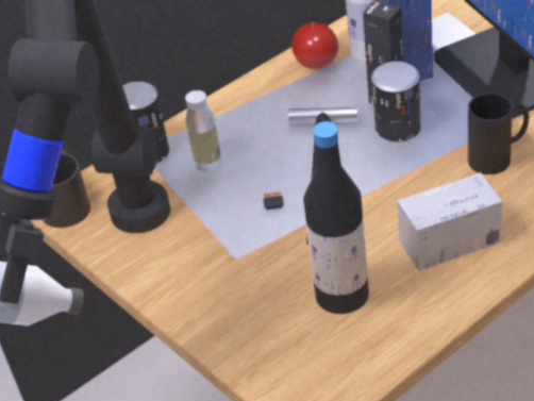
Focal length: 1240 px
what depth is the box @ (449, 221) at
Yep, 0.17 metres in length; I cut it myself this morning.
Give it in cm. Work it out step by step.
Physical size = 17.0 cm (your figure)
Edges: (399, 238), (501, 204)
Size in the image = sqrt((501 - 399)**2 + (238 - 204)**2) = 108 px
Depth = focal length * physical size / size in the image = 1240 * 17.0 / 108 = 195.2 cm
